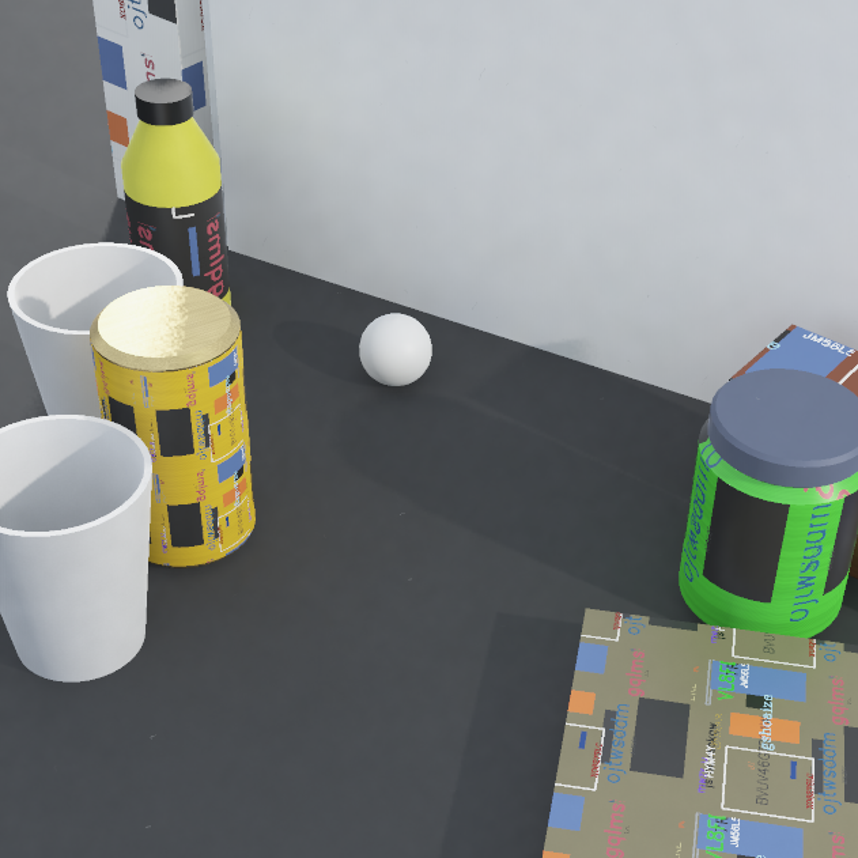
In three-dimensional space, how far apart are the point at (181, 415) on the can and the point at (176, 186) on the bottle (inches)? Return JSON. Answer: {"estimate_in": 8.1}
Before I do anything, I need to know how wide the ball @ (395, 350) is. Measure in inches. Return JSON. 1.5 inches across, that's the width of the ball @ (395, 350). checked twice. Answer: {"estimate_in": 1.5}
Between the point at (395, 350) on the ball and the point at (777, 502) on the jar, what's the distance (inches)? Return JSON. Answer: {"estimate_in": 10.5}
